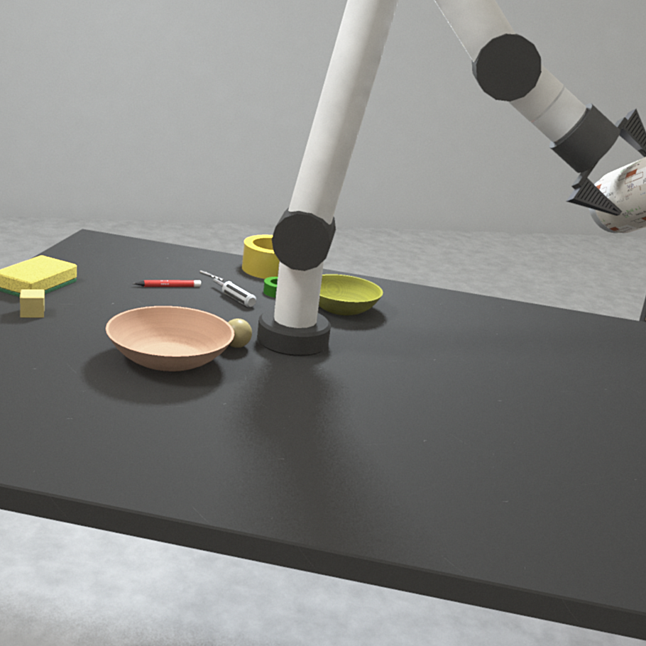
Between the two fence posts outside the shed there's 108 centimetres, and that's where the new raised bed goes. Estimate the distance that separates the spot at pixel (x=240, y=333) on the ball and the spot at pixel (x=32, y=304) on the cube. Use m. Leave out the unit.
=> 0.295
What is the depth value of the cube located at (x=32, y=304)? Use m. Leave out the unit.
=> 1.184
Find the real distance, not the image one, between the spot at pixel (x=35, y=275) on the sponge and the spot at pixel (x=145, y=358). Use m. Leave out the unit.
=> 0.329
